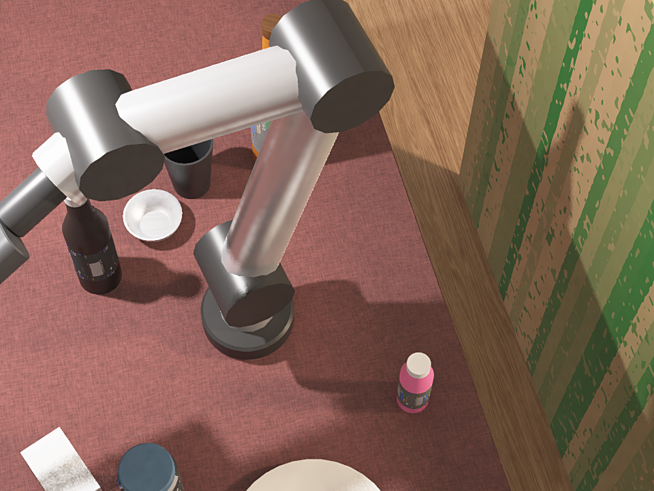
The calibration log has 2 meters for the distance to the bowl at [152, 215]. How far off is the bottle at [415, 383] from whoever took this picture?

1.77 meters.

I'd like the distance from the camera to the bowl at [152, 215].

2 meters.

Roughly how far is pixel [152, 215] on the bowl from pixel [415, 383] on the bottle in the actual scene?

0.51 meters.

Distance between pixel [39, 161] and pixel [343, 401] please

0.62 meters.

